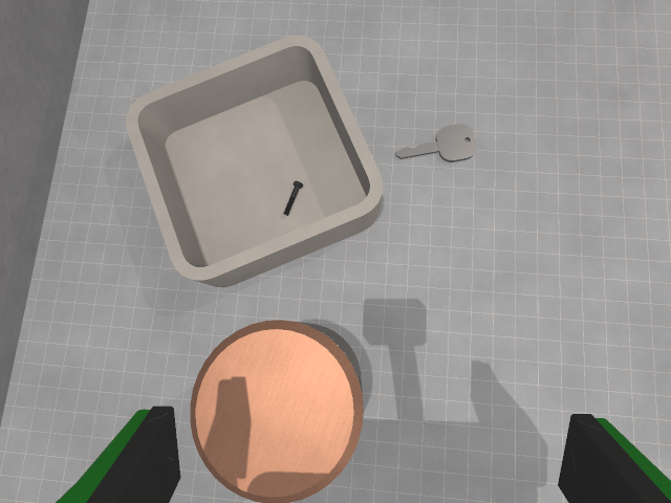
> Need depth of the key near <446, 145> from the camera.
30.4 centimeters
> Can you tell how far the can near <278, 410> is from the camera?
17.4 centimeters
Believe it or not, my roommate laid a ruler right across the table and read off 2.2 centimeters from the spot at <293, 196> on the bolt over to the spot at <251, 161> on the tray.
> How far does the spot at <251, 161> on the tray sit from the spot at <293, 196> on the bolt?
2.2 centimeters
